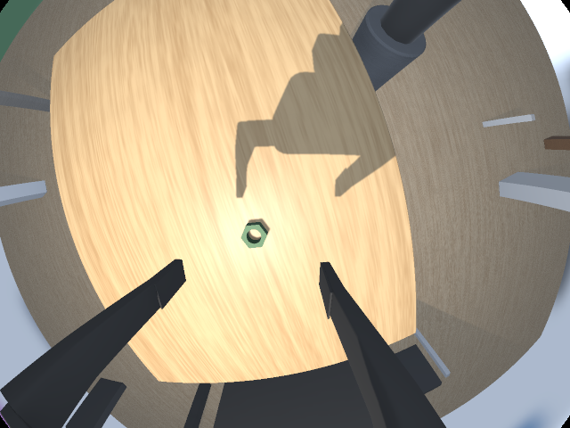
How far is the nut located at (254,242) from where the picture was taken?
9.5 in
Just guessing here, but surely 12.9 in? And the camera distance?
9.5 in
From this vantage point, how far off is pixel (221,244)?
9.8 in
